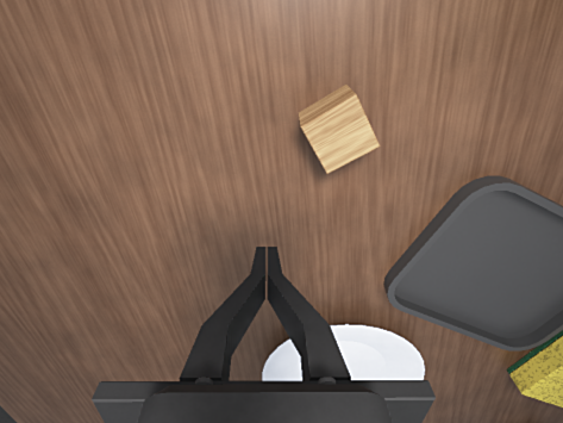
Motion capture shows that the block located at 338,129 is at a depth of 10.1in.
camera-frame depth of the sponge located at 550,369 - 17.1in
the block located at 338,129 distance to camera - 10.1in
